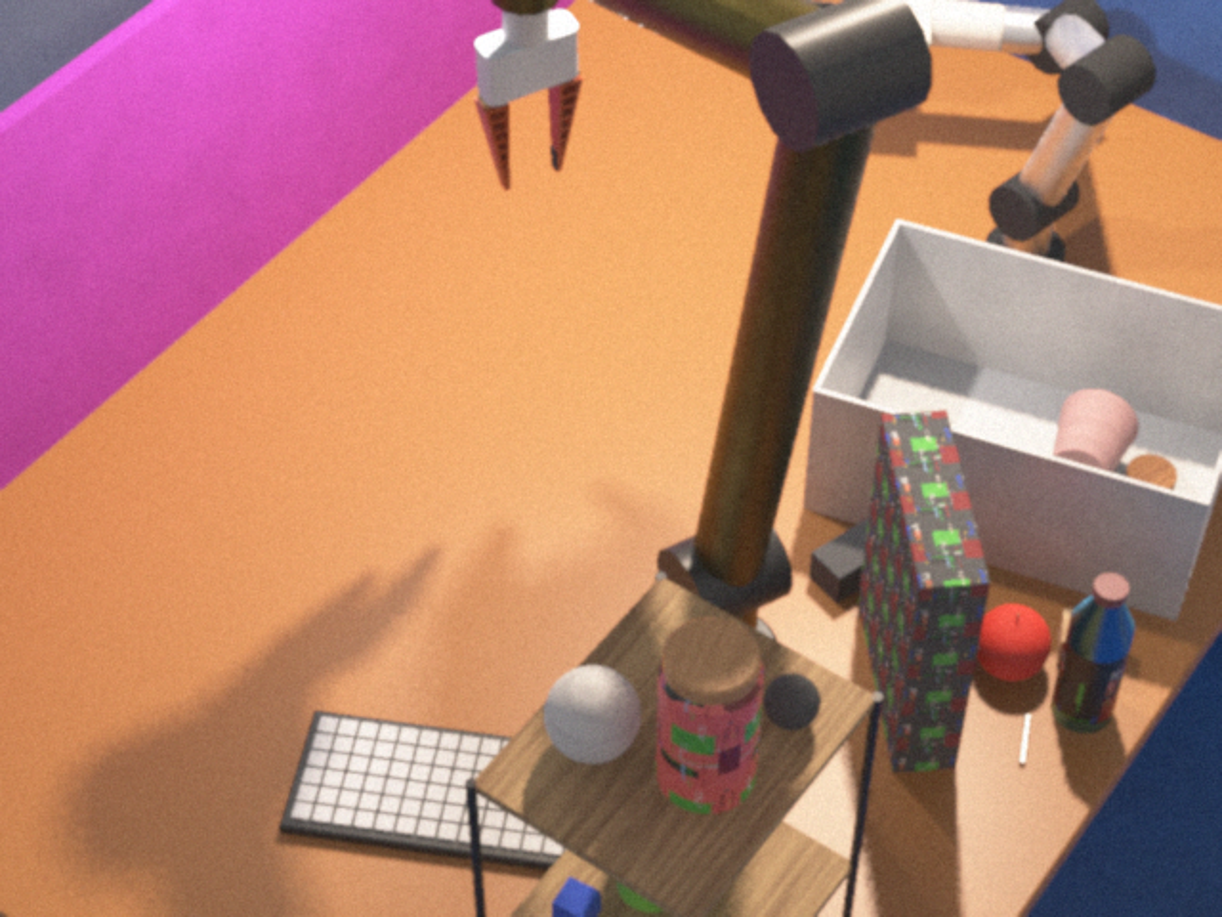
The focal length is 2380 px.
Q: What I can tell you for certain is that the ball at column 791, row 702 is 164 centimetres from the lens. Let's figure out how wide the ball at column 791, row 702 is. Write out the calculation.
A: Depth ~ 164.0 cm (your figure)
Edge pixels: (772, 682), (811, 721)
Span in pixels = sqrt((811 - 772)**2 + (721 - 682)**2) = 55 px
Actual span = depth * span in pixels / focal length = 164.0 * 55 / 2380 = 3.8 cm
